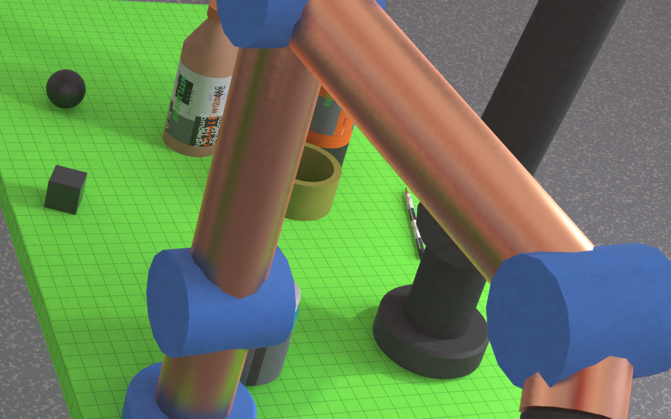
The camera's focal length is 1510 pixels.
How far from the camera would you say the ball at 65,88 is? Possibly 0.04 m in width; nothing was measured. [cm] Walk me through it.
Actual size: about 4.5 cm
Opposite edges: (46, 89), (85, 89)
Size in pixels = 85 - 46 = 39 px
Distance = focal length * actual size / size in pixels = 1510 * 4.5 / 39 = 174.2 cm
